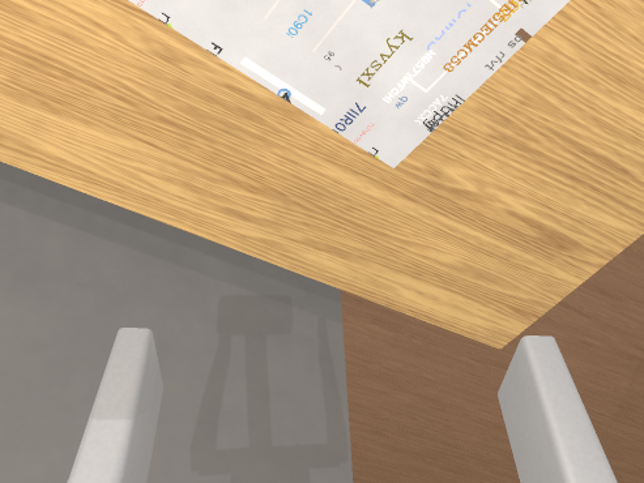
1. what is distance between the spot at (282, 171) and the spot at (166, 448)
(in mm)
About 352 mm.
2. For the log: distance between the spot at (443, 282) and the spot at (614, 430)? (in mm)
About 1989 mm.
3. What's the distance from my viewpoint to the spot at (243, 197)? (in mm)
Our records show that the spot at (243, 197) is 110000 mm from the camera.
110000 mm can't be right. It looks like about 460 mm.
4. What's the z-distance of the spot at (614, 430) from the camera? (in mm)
About 2219 mm.
